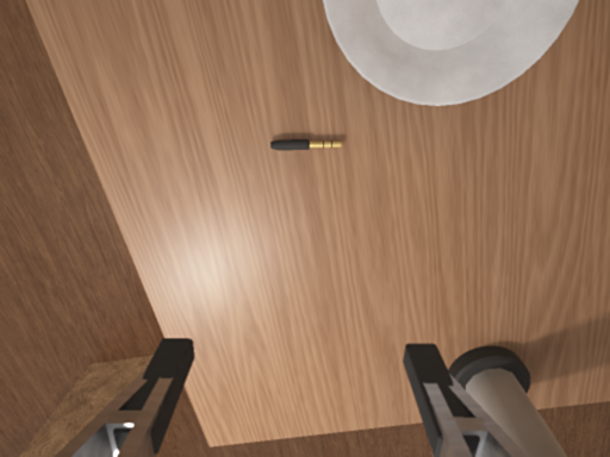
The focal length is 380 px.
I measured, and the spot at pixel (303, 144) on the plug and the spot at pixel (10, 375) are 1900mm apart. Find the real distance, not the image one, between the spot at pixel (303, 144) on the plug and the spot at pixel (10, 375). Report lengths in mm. 1900
